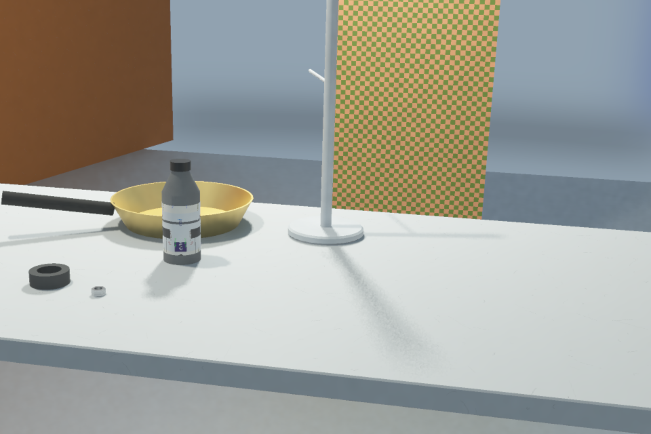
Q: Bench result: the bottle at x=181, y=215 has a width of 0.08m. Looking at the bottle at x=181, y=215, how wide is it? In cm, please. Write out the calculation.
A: Physical size = 8.0 cm (given)
No estimate is needed, so the answer is 8.0 cm.
